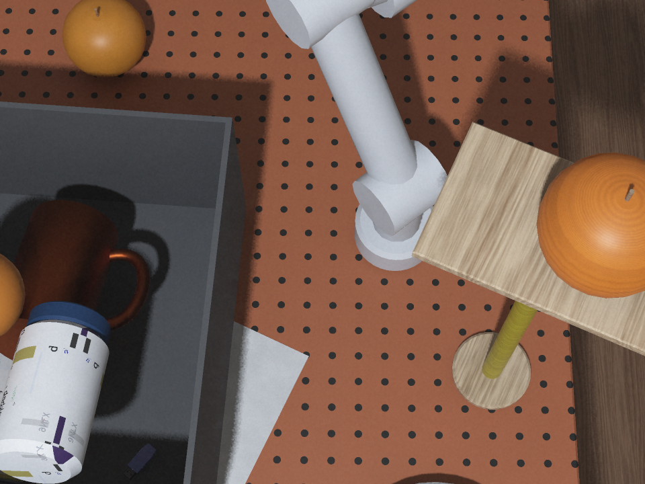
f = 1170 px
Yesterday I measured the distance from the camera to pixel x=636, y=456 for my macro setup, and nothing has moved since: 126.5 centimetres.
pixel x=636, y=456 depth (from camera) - 126.5 centimetres
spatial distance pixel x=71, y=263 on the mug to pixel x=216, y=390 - 11.3 centimetres
